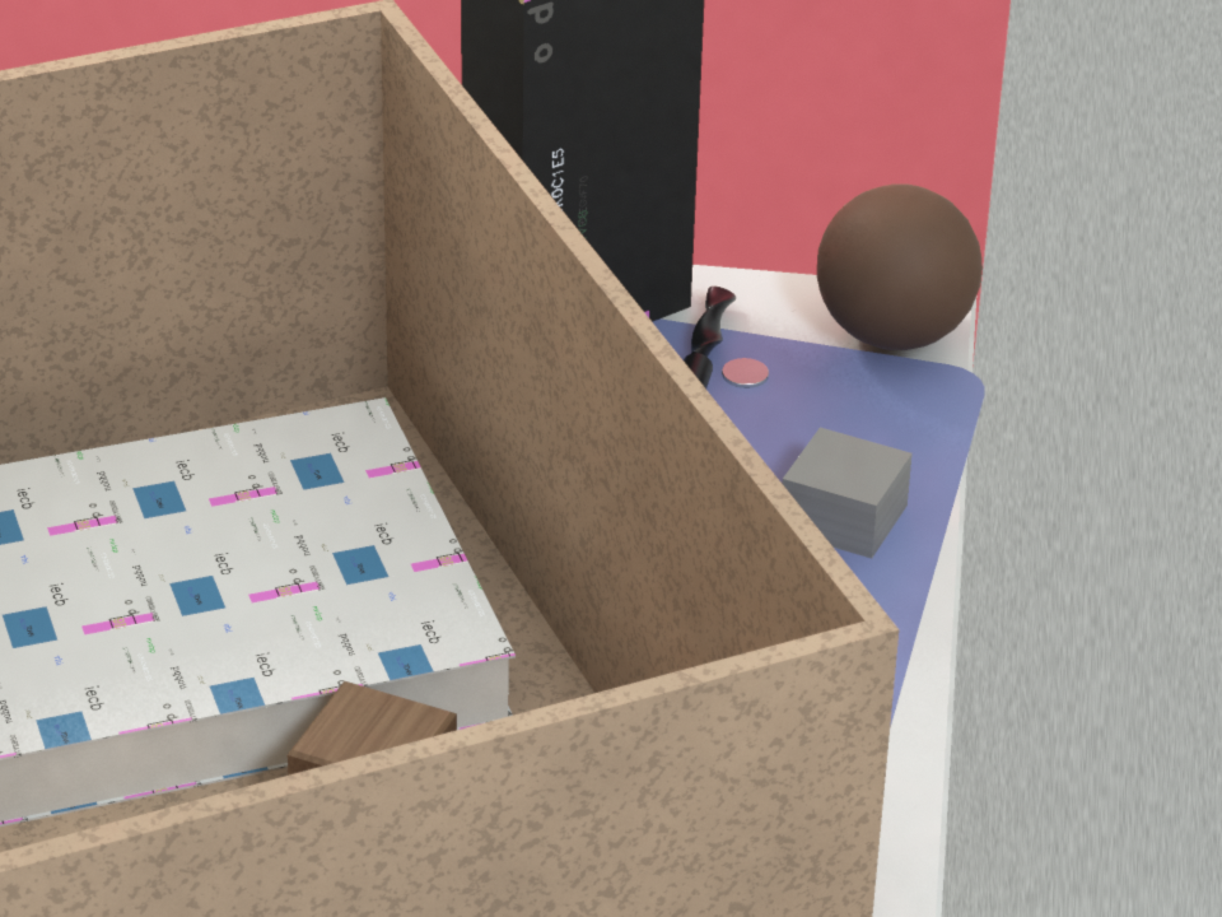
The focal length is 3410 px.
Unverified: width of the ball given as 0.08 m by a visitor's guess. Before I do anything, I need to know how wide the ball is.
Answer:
roughly 0.07 m
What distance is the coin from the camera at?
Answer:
roughly 1.36 m
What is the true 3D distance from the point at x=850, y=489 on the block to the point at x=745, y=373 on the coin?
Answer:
roughly 0.12 m
